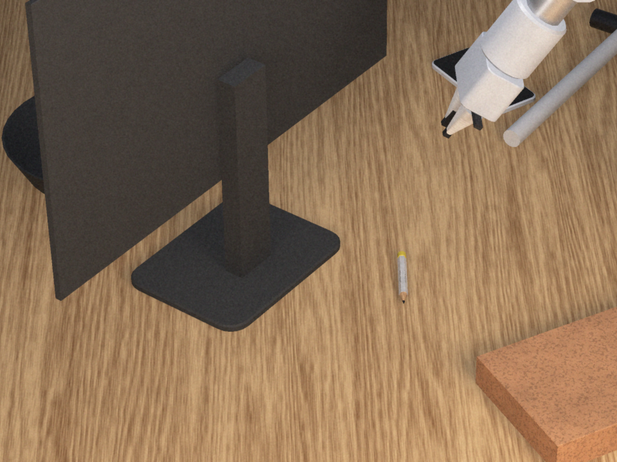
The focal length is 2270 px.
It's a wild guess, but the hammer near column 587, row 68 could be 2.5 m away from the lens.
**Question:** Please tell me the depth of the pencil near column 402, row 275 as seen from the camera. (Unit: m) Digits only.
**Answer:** 2.66

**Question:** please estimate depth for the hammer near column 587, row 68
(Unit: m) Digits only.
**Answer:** 2.99

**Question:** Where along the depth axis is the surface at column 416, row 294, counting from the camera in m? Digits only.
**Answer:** 2.65

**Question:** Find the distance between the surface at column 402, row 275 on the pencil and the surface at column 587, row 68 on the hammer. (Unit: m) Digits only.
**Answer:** 0.49

